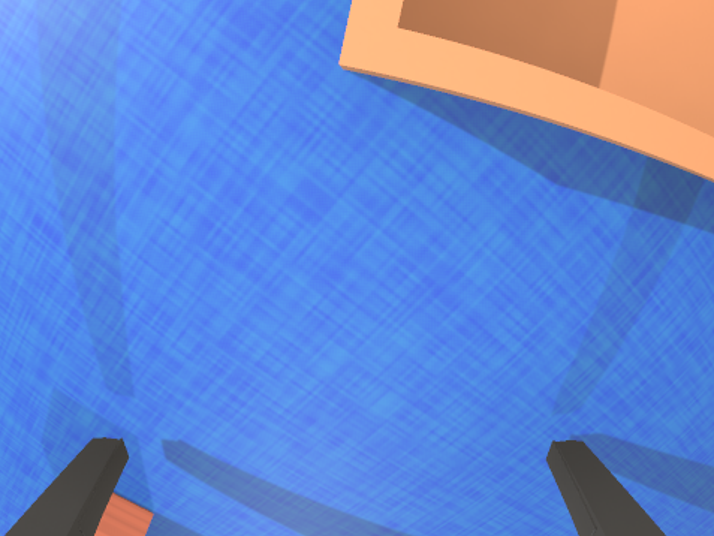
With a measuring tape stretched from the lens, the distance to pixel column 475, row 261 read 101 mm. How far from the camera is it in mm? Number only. 101
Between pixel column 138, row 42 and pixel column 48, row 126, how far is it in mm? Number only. 29
